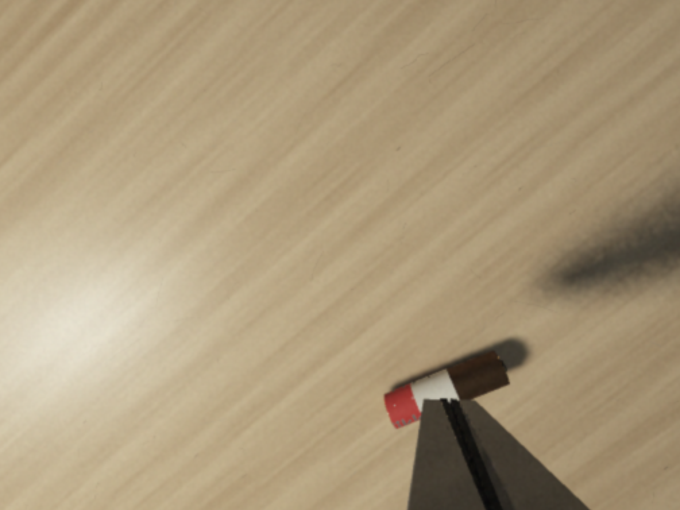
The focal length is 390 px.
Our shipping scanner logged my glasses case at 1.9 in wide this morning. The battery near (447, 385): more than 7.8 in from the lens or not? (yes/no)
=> No
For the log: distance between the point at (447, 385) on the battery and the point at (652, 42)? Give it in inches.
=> 6.1 in
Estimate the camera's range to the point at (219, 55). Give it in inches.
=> 6 in
